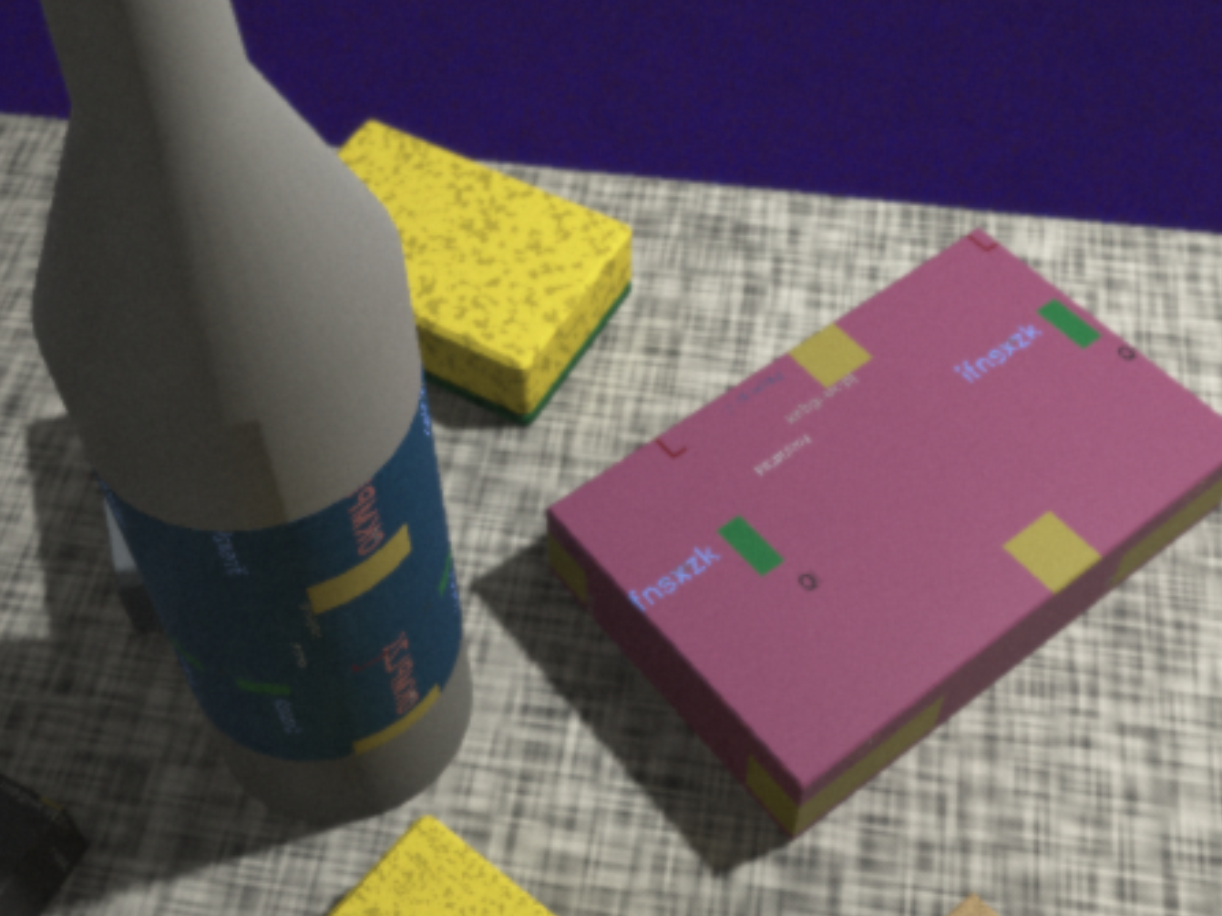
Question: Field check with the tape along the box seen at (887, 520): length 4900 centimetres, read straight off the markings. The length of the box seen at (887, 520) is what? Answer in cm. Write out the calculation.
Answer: 4900 centimetres can't be right, so I'll go by the picture.
Distance from the camera ~ 49.3 cm
Endpoints: (654, 688), (1109, 329)
Apparent size = sqrt((1109 - 654)**2 + (688 - 329)**2) = 580 px
Focal length ~ 1660 px
Actual size = distance from the camera * apparent size / focal length = 49.3 * 580 / 1660 = 17.2 cm
